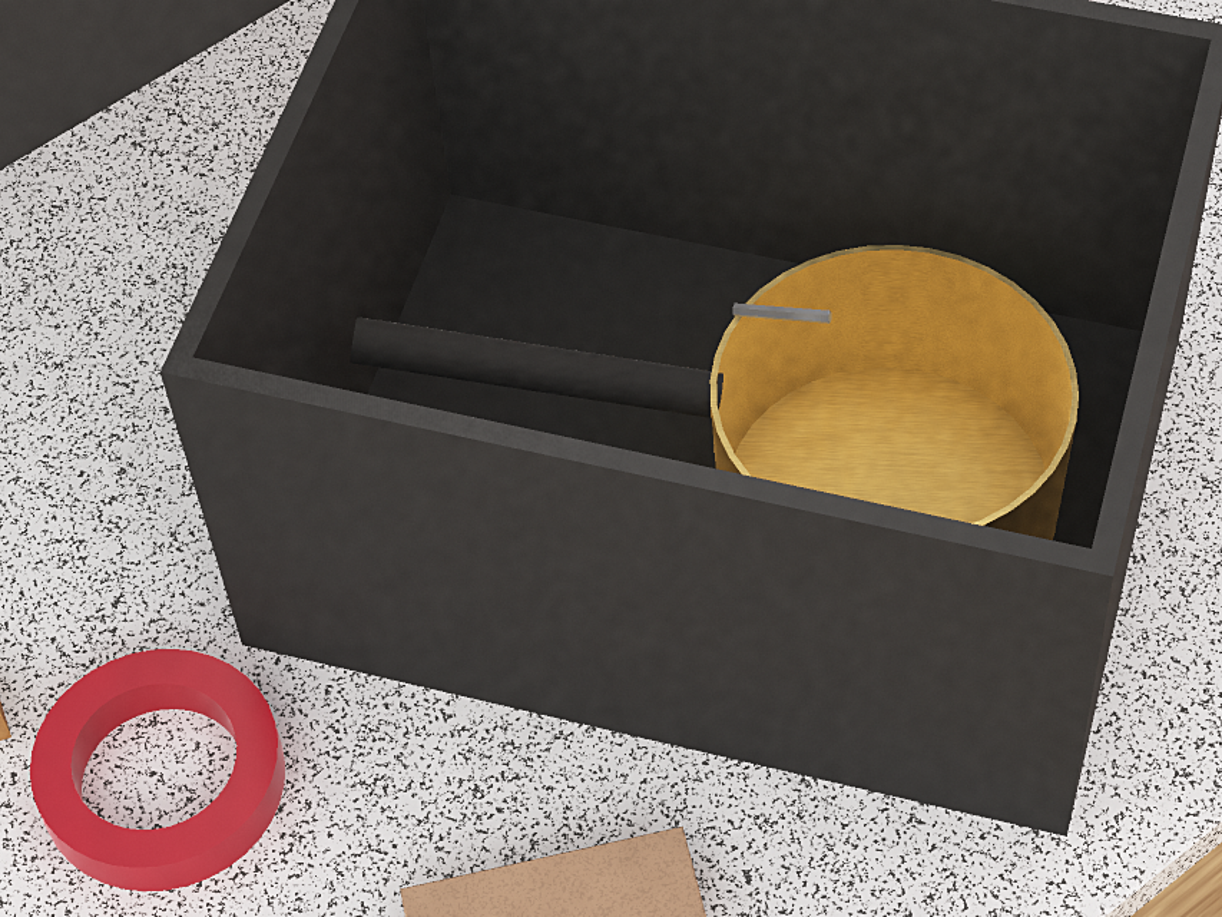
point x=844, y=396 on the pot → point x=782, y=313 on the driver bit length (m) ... 0.11
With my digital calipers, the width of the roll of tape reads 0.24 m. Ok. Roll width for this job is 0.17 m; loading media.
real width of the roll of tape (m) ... 0.24
